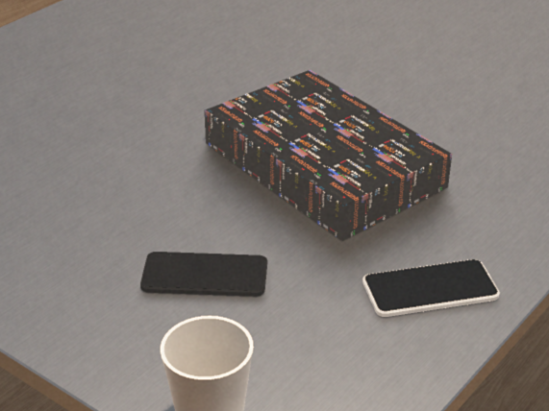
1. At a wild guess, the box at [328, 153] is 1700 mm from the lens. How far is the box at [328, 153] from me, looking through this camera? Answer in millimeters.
1378 mm
